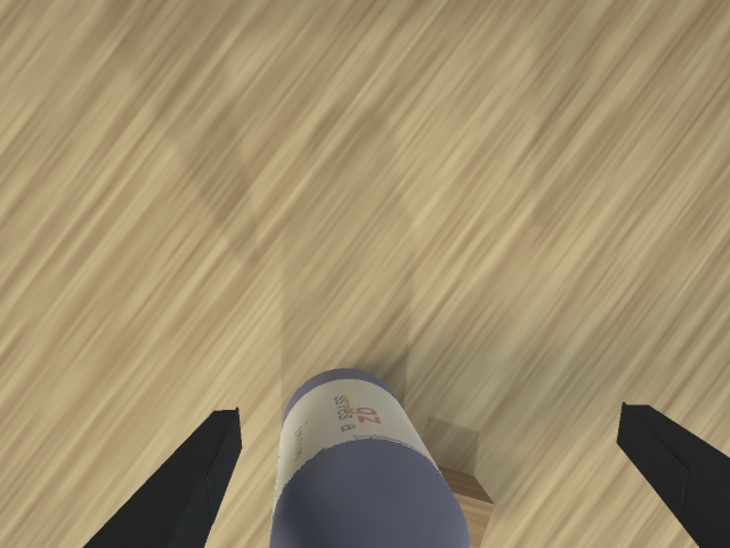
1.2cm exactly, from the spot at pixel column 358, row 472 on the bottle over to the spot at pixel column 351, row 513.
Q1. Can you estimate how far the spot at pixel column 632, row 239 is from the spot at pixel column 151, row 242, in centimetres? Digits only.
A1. 23.2

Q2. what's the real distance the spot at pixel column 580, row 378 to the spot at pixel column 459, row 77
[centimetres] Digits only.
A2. 16

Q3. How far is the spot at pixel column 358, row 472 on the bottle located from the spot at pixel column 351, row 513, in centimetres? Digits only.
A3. 1.2

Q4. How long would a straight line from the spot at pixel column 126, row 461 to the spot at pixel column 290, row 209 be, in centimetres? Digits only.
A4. 13.7

